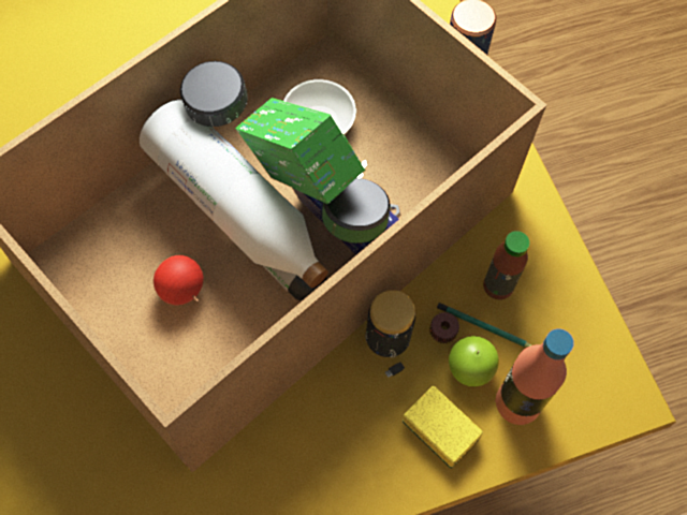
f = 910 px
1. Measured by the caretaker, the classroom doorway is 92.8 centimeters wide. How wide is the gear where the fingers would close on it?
Approximately 3.7 centimeters.
